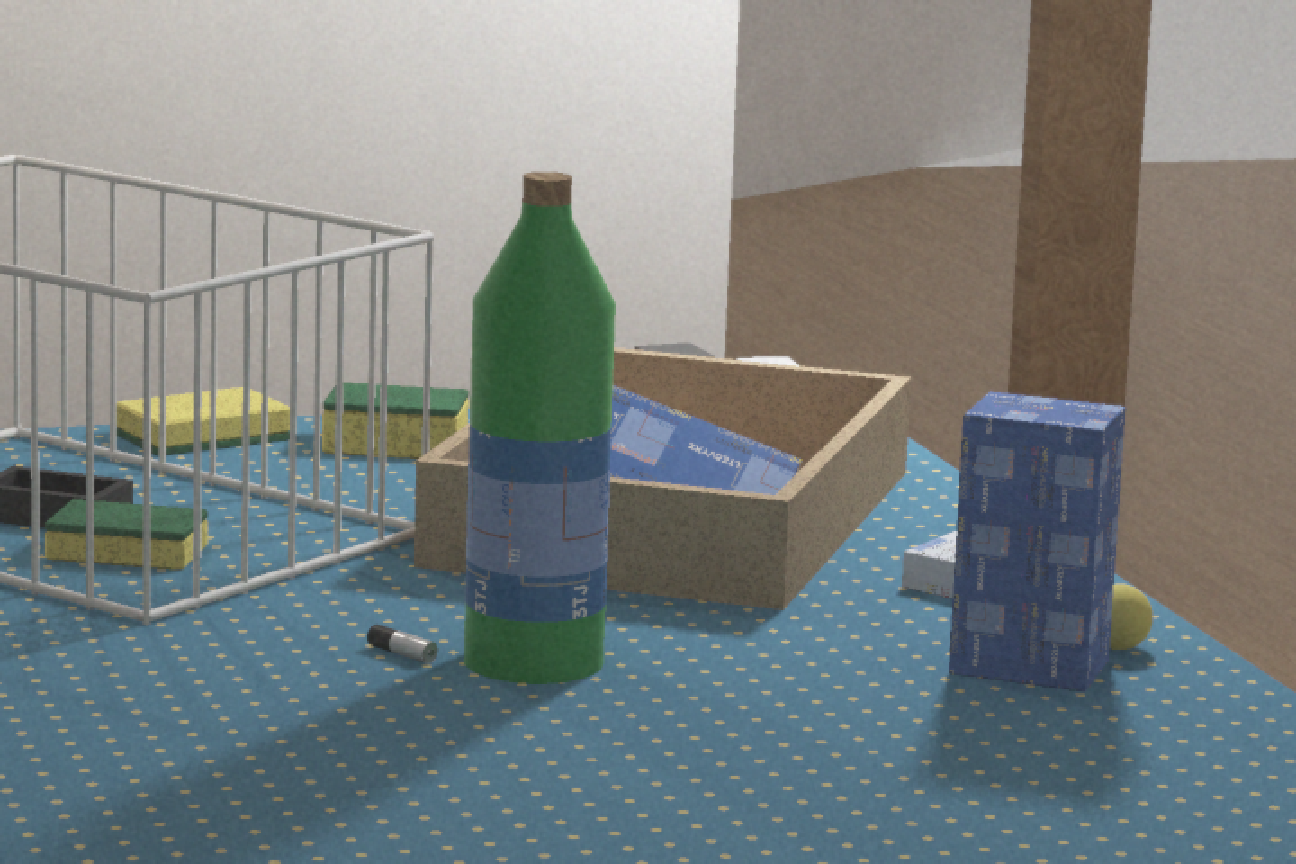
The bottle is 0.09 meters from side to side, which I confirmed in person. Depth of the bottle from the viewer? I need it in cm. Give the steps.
Real size ≈ 9.0 cm (from the question)
Opposite edges: (471, 425), (611, 429)
Size in pixels = sqrt((611 - 471)^2 + (429 - 425)^2) = 140 px
Focal length ≈ 3810 px
Depth = focal length * real size / size in pixels = 3810 * 9.0 / 140 = 244.9 cm
